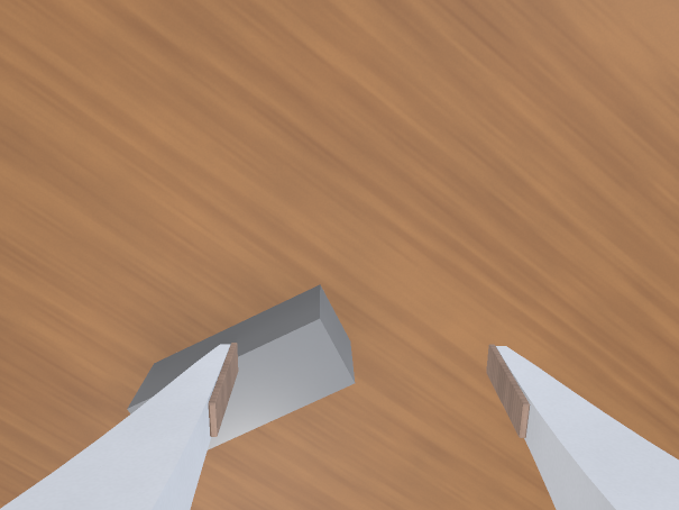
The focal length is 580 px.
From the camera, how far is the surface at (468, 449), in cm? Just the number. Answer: 30
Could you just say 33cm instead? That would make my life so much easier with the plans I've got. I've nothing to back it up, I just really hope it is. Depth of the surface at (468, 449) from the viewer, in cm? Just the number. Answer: 30
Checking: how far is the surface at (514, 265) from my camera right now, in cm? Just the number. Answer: 27
